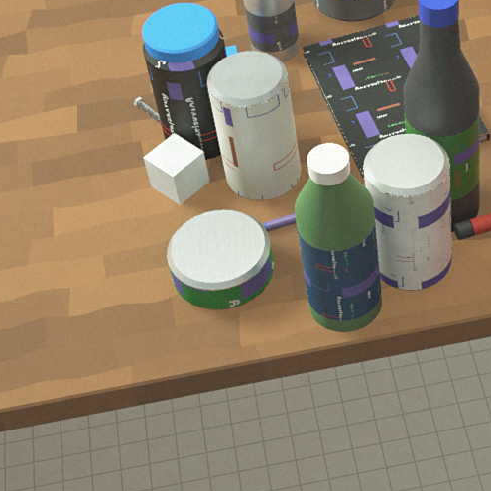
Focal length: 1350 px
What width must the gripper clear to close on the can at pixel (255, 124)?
0.064 m.
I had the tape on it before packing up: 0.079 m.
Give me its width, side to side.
0.079 m.
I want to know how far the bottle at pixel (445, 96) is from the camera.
1.285 m.
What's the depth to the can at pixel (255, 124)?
1.376 m.
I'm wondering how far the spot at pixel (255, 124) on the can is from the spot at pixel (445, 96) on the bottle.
0.211 m.
